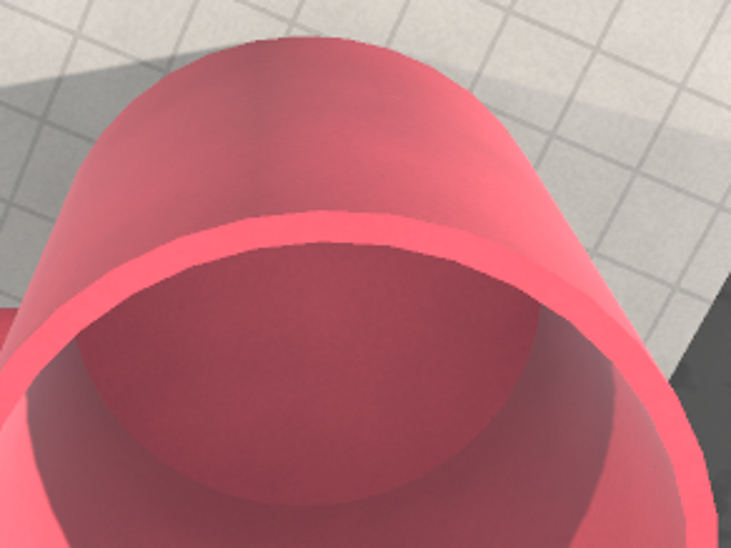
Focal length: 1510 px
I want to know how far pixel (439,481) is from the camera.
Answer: About 23.4 cm.
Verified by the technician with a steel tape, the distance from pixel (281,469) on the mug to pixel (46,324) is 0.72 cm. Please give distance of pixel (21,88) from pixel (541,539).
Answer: About 9.7 cm.
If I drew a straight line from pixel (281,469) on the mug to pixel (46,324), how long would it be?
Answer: About 10.1 cm, going by the photo. Is 0.72 cm a typo?
